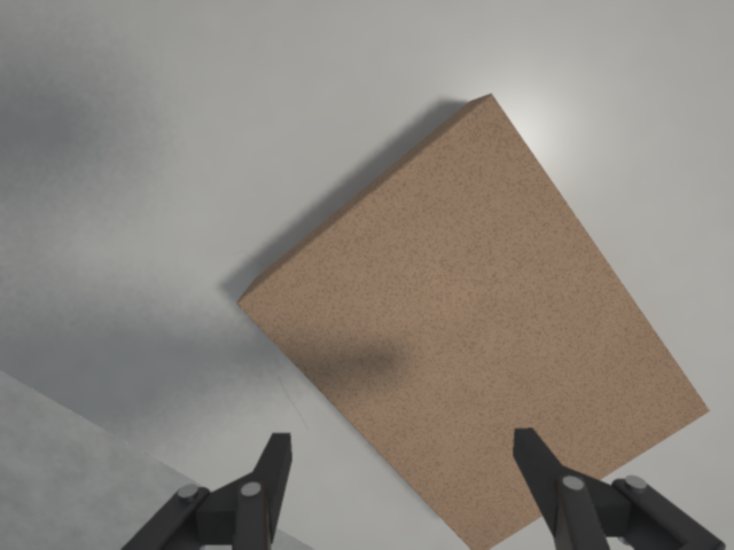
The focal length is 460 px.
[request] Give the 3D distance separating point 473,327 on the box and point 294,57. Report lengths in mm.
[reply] Approx. 158 mm
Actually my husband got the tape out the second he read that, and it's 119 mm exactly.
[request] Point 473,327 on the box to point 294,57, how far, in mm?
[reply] 119 mm
